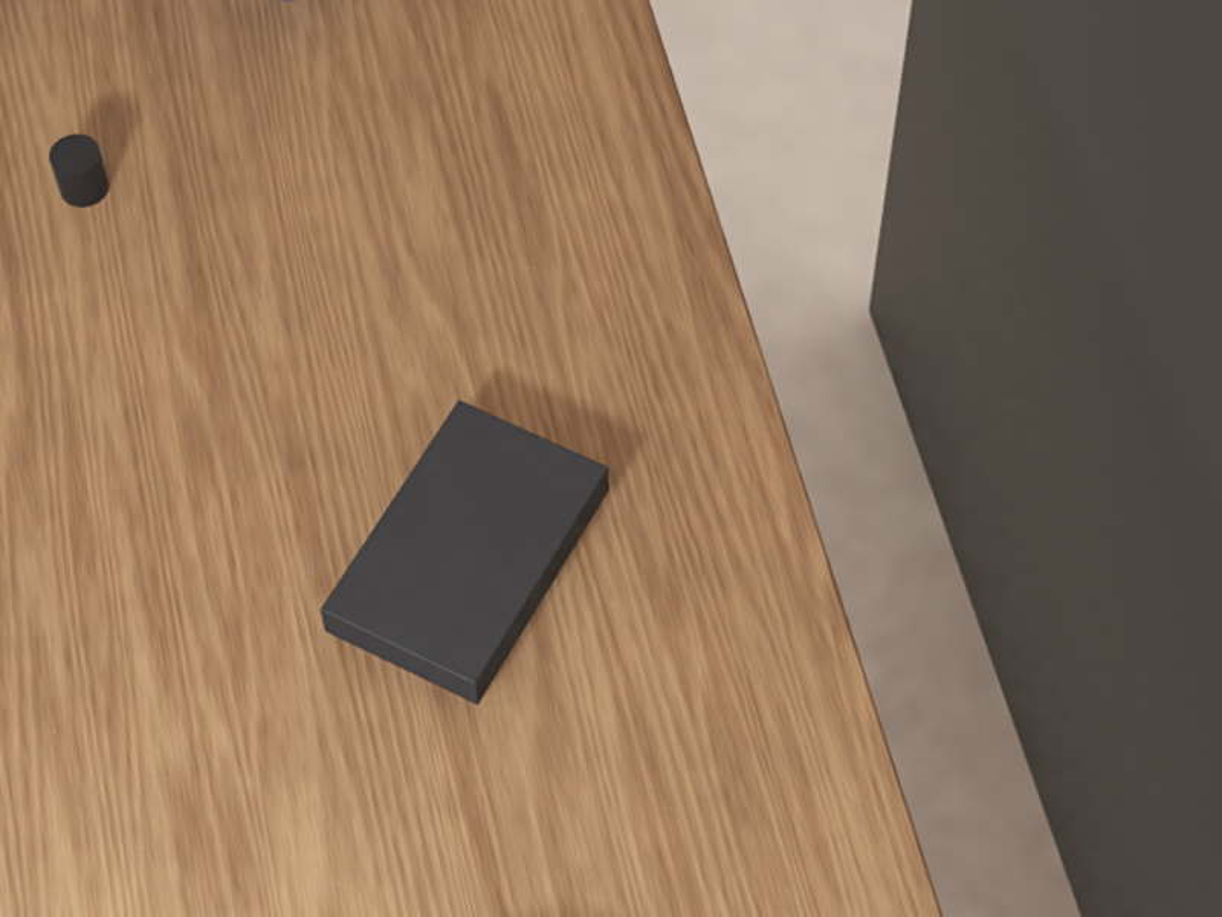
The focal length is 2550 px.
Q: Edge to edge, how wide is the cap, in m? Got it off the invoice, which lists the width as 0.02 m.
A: 0.02 m.
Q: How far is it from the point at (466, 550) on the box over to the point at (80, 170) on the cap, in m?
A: ~0.23 m.
